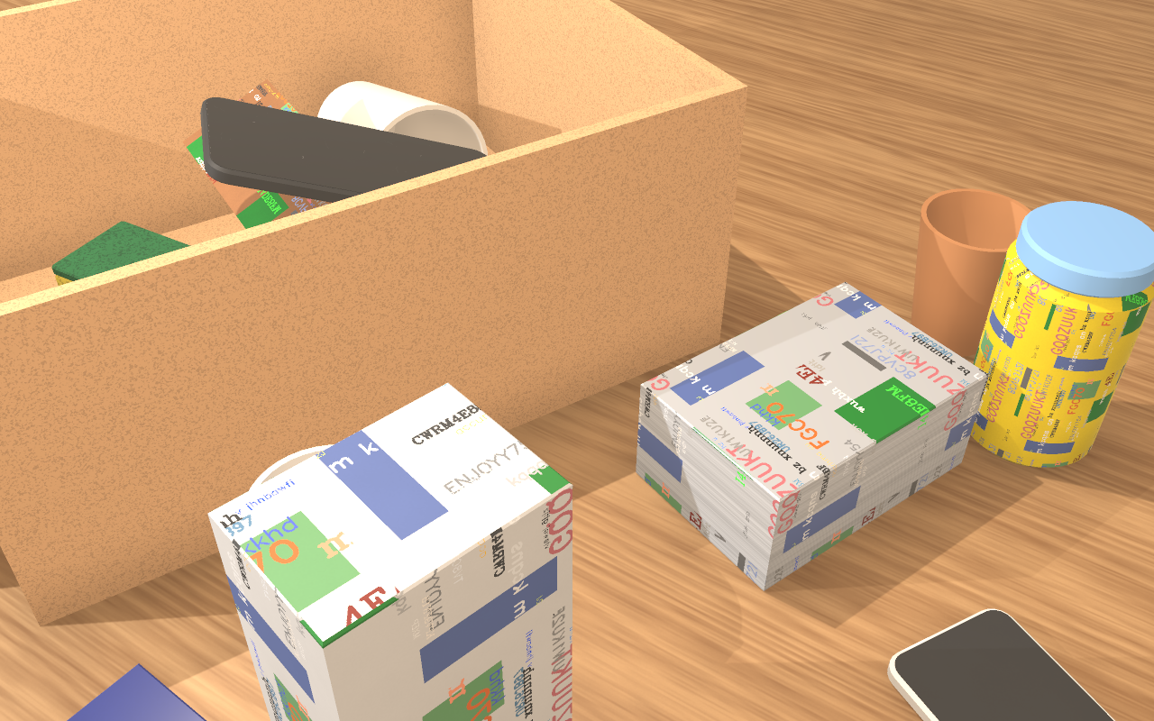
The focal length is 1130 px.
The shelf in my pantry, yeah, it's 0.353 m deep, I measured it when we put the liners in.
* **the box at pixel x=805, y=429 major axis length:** 0.162 m
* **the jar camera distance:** 0.549 m
